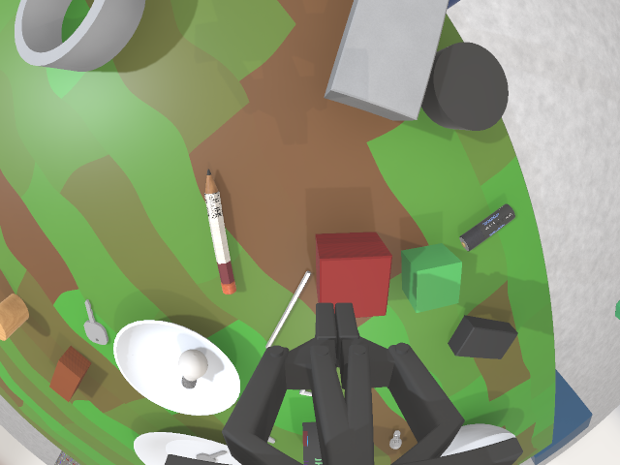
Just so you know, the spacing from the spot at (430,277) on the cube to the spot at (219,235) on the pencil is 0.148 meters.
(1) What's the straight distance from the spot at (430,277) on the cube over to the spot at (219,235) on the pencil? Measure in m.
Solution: 0.148
